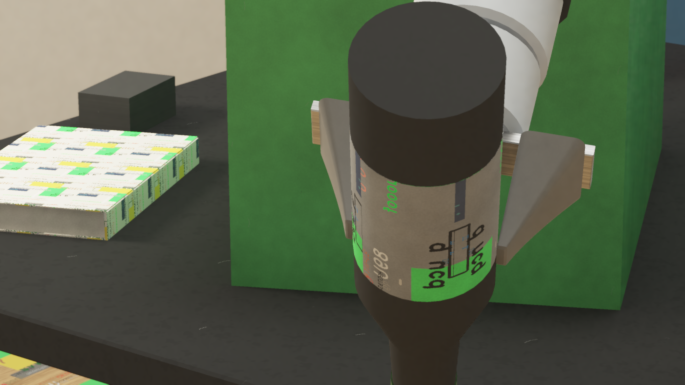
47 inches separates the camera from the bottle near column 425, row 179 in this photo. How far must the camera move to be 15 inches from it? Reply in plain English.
Going by the figure you gave, it's 32 inches.

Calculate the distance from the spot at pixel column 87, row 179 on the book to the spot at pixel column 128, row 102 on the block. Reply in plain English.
Straight line: 9.9 inches.

